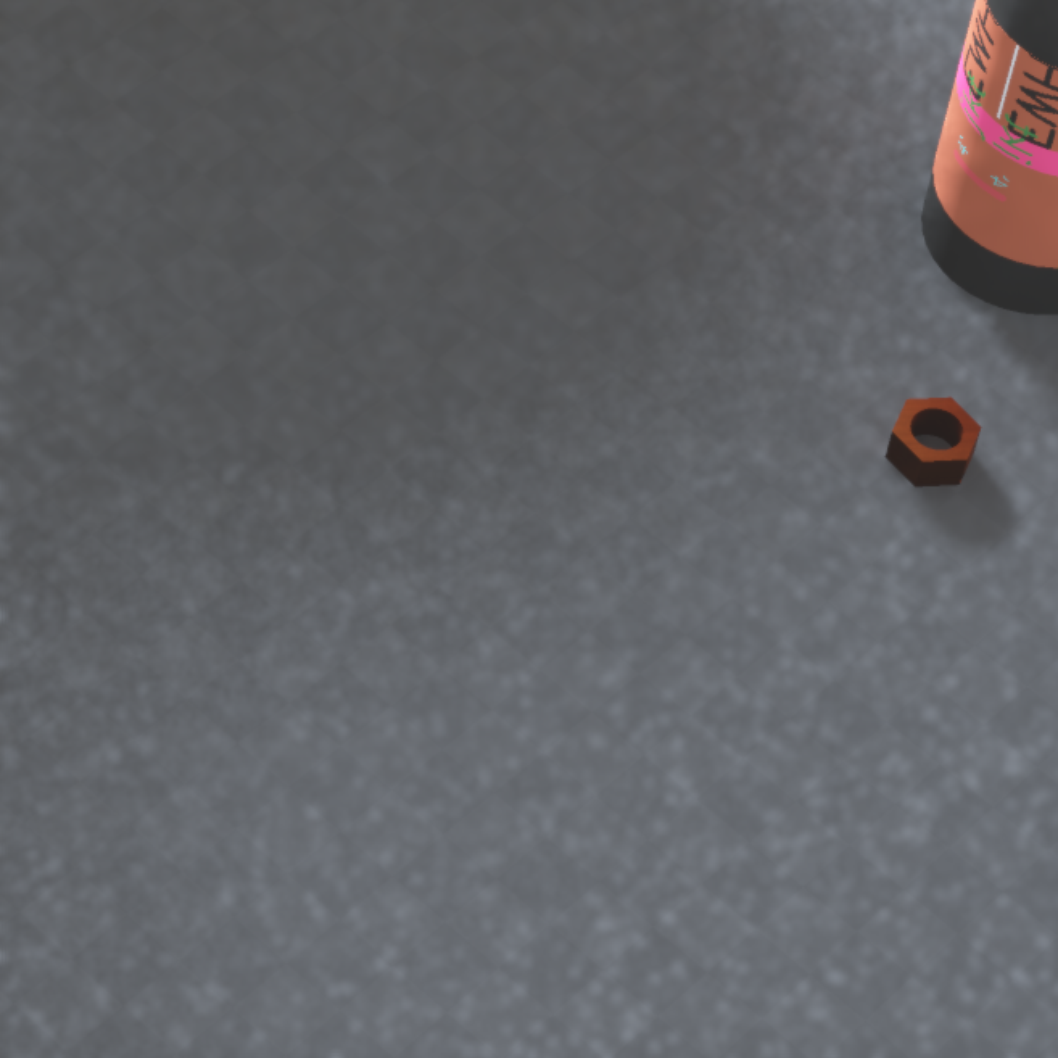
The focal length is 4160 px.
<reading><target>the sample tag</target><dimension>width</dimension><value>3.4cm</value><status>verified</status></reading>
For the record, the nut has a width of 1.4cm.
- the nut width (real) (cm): 1.4
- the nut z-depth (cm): 71.6
